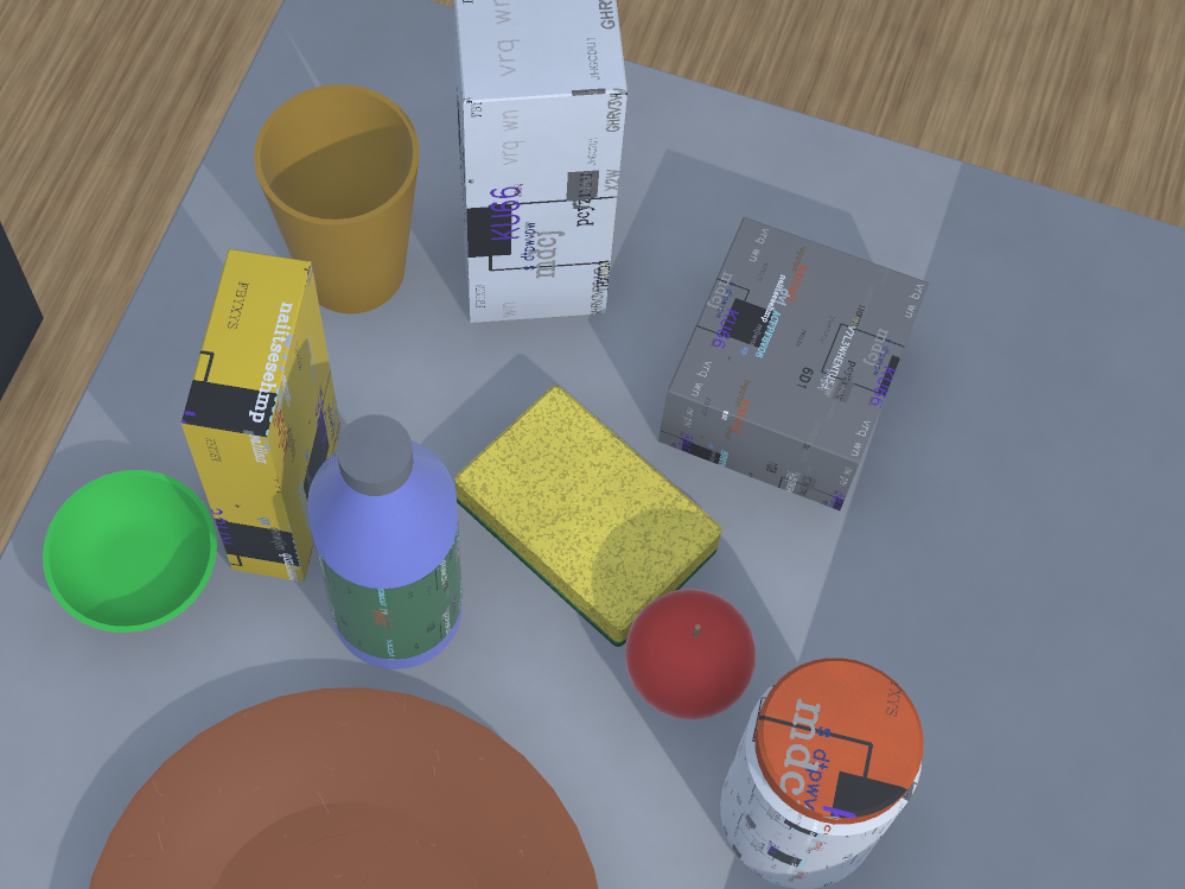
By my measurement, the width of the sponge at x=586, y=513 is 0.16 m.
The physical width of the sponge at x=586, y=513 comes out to 0.16 m.
